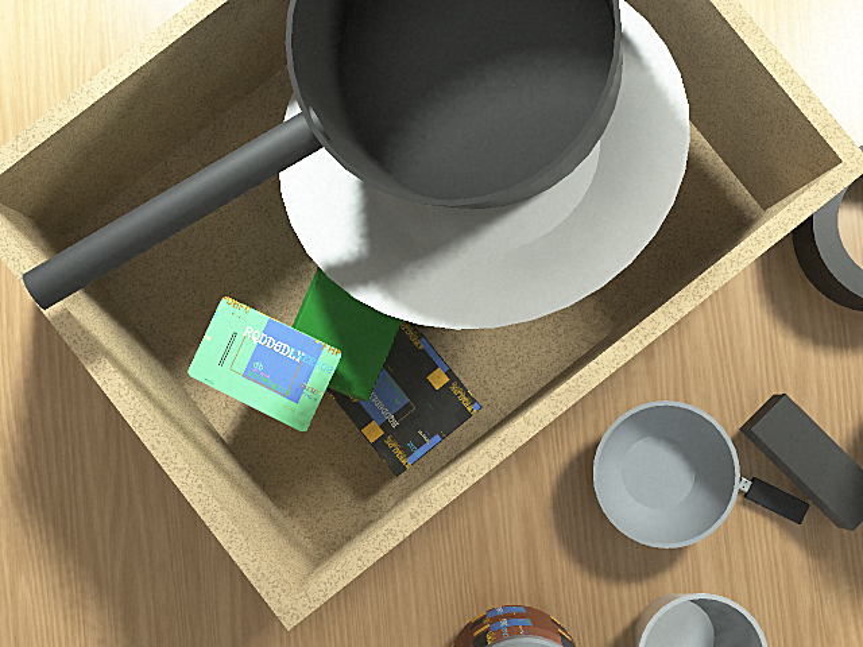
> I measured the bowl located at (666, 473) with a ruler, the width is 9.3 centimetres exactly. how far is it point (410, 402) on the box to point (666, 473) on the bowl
17.8 centimetres
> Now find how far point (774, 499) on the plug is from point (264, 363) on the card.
34.6 centimetres
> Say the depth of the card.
78.9 centimetres
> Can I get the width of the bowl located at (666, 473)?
9.3 centimetres
